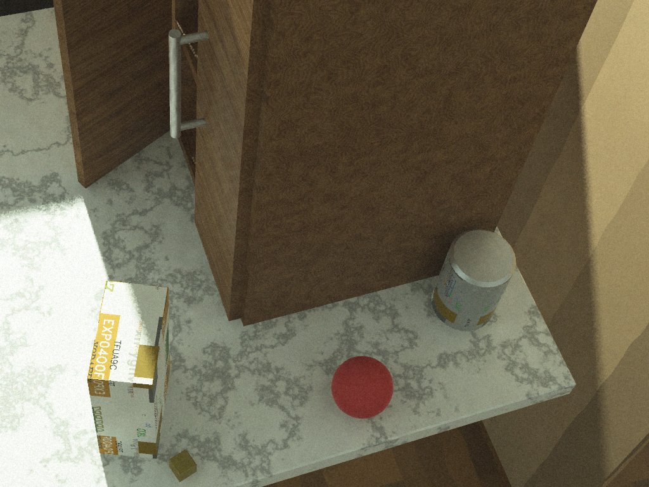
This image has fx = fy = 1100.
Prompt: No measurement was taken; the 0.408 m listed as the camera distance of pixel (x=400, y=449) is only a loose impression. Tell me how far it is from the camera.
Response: About 2.055 m.

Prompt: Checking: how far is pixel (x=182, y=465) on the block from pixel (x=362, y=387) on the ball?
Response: About 0.201 m.

